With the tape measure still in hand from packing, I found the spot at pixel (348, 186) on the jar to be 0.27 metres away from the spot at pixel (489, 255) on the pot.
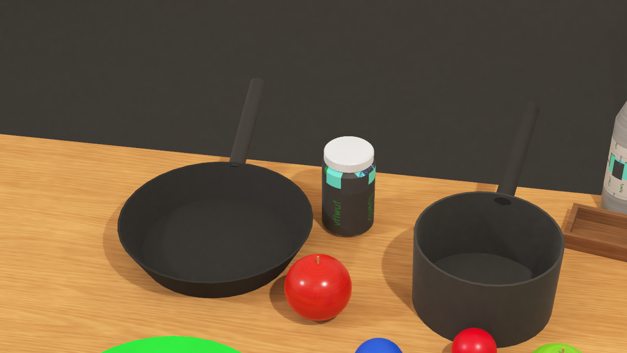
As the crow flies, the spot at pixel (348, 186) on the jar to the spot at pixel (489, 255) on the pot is 0.27 metres.
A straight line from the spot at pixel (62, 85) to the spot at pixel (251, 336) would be 2.97 metres long.
